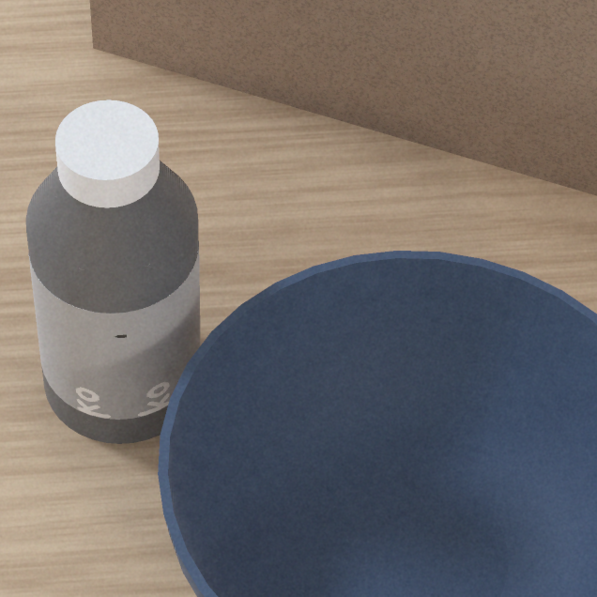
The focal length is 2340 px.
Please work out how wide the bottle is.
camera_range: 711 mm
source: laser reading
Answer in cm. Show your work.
Depth ~ 71.1 cm (given)
Edge pixels: (31, 274), (198, 270)
Span in pixels = sqrt((198 - 31)**2 + (274 - 270)**2) = 167 px
True span = depth * span in pixels / focal length = 71.1 * 167 / 2340 = 5.1 cm
